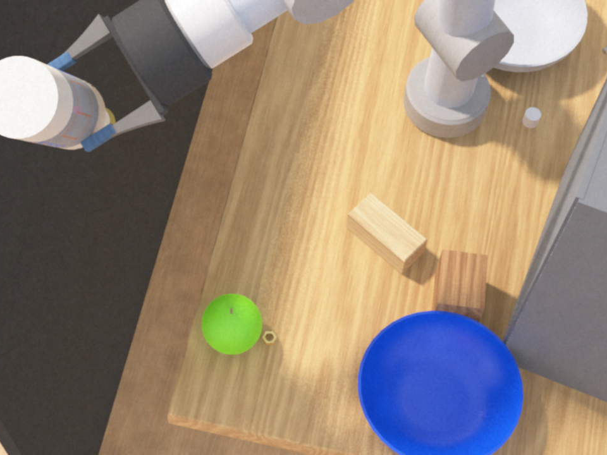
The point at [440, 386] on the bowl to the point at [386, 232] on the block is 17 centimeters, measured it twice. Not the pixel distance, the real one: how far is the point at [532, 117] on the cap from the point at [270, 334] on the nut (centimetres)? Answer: 39.2
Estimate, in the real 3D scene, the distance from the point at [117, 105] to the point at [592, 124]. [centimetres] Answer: 67.9
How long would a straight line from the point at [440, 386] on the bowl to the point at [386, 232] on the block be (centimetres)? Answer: 17
